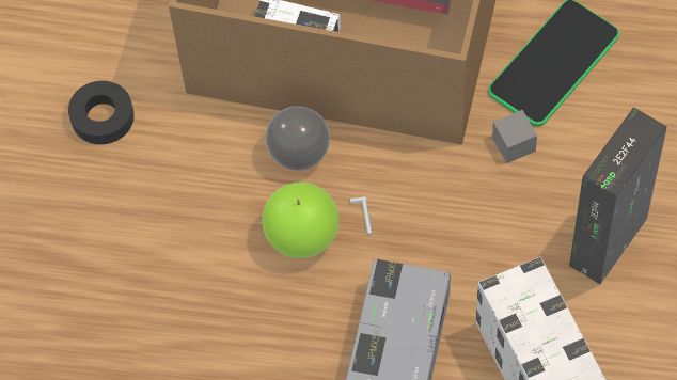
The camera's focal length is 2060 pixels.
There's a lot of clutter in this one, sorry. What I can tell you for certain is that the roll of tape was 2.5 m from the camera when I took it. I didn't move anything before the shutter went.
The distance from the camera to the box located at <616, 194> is 2.22 m.
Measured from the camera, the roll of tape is 2.5 m away.
